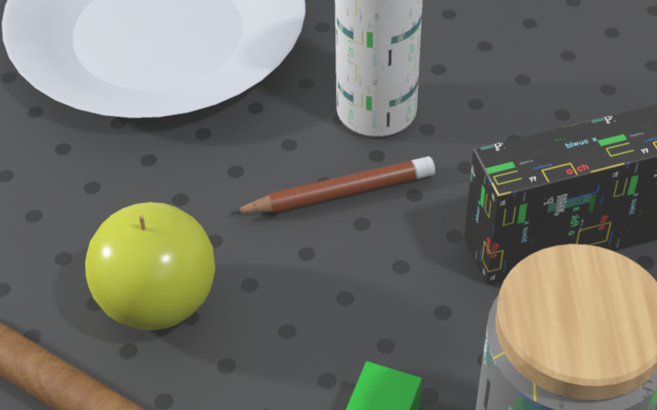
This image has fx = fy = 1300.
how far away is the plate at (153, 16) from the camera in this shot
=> 924 millimetres from the camera.
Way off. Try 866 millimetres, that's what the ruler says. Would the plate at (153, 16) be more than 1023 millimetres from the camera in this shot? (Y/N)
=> N
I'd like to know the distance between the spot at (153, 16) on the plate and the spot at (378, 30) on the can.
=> I get 203 millimetres.
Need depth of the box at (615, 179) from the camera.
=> The camera is 685 millimetres from the box at (615, 179).
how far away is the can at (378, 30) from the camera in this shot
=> It's 726 millimetres away.
